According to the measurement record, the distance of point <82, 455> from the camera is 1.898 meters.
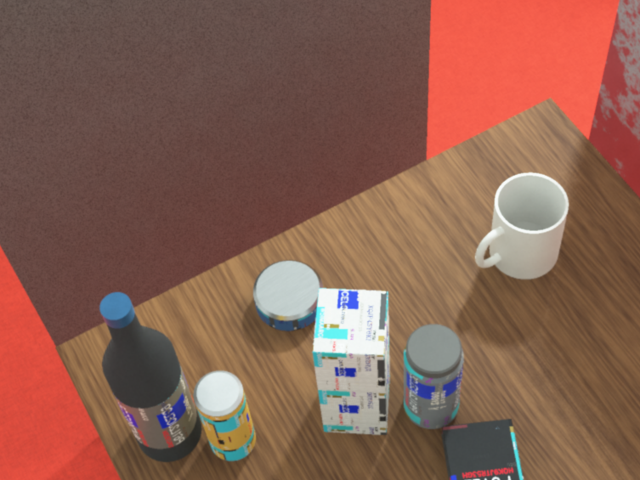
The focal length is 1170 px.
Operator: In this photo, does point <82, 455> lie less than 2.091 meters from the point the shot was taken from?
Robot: Yes.
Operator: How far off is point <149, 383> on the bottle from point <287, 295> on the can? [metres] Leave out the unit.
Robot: 0.223
